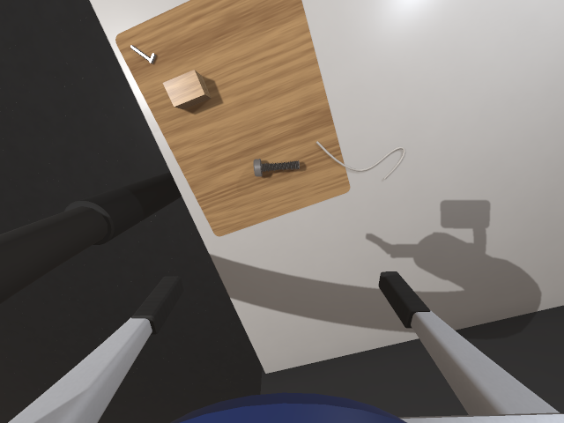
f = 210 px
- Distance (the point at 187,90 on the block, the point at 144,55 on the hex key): 0.09 m
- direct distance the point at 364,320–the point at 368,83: 0.5 m
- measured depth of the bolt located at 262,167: 0.37 m
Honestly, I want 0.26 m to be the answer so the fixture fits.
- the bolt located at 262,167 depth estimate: 0.37 m
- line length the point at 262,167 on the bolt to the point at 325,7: 0.25 m
